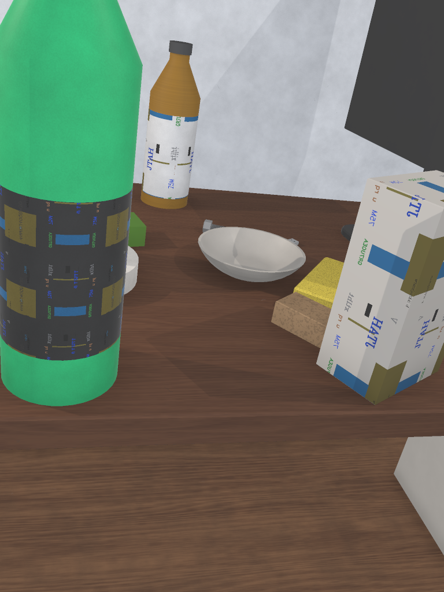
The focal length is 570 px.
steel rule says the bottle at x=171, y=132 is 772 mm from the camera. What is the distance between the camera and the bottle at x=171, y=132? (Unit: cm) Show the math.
Depth = 77.2 cm (as stated)
So the depth is 77.2 cm.
